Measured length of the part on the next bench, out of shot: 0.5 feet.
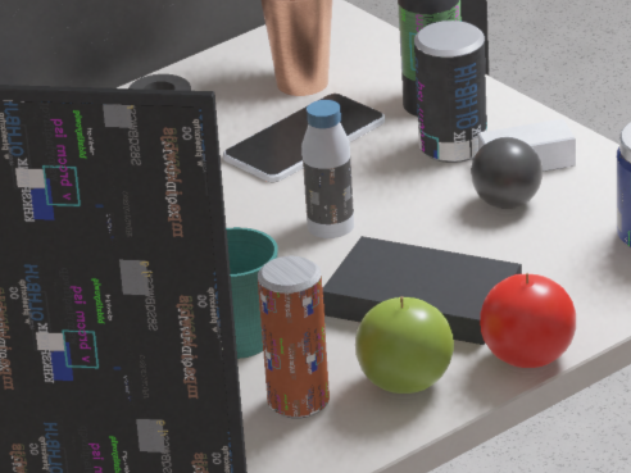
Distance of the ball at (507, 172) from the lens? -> 9.5 feet
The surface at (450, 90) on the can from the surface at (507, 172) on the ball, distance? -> 0.4 feet
